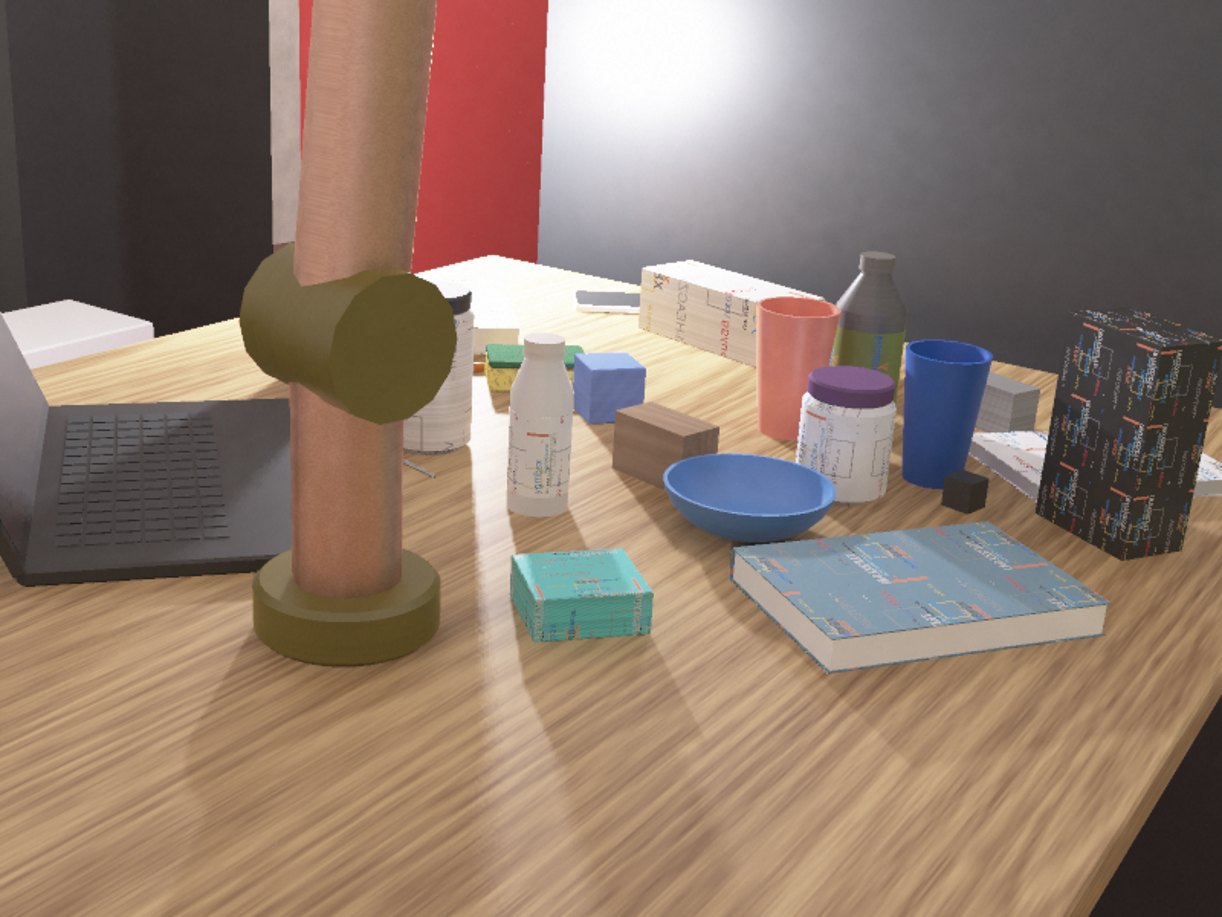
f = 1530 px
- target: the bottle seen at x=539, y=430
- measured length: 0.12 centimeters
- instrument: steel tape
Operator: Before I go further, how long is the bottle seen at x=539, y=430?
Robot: It looks closer to 13.4 centimeters, so I'd double-check that 0.12 centimeters.
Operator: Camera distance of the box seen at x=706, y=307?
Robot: 155.6 centimeters
